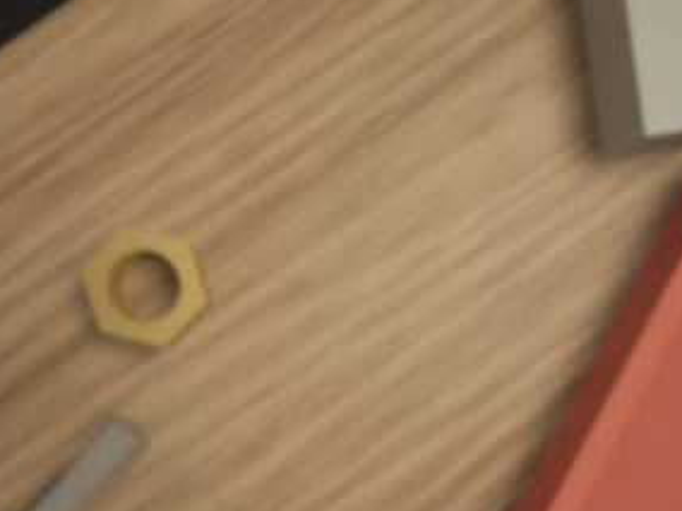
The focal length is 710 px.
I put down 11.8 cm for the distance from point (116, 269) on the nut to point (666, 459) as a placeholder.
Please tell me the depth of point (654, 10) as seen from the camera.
About 13 cm from the camera.

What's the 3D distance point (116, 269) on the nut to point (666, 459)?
11.2 cm or so.

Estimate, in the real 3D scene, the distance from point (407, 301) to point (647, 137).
5.2 cm

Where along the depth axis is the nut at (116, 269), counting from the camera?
Roughly 13 cm.

